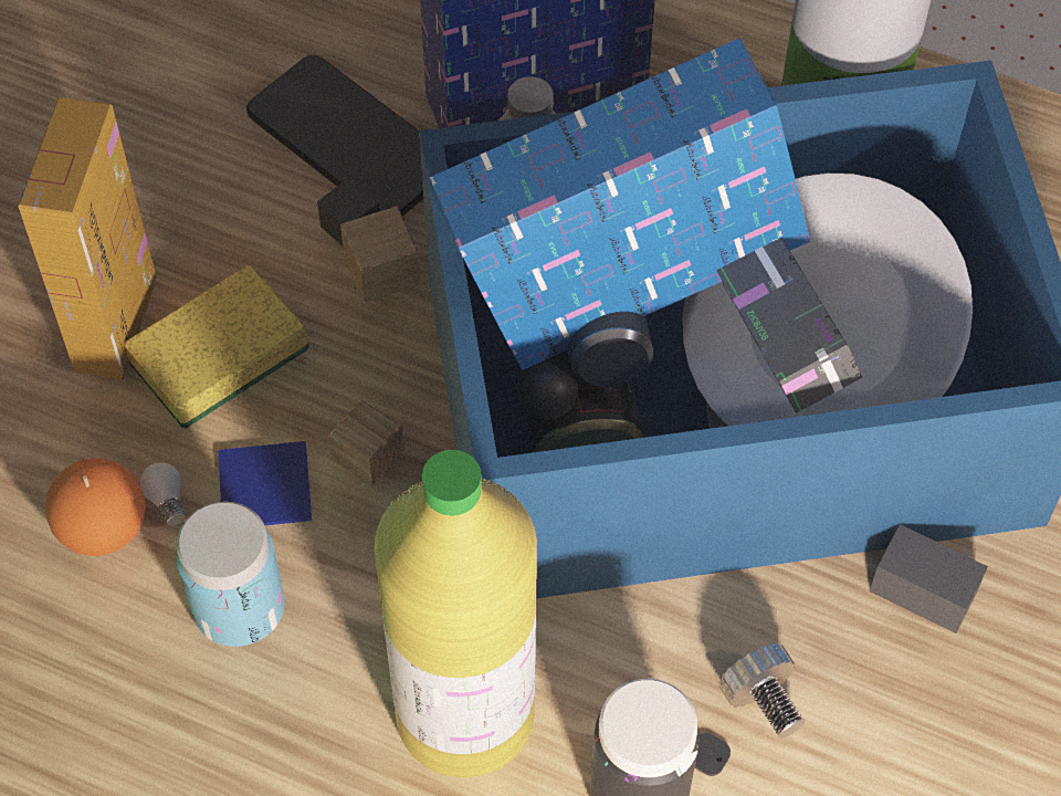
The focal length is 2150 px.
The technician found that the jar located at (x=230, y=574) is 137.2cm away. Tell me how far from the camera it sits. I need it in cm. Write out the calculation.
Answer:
Distance from the camera ≈ 137.2 cm (from the question)
There's nothing to calculate: the depth is 137.2 cm.
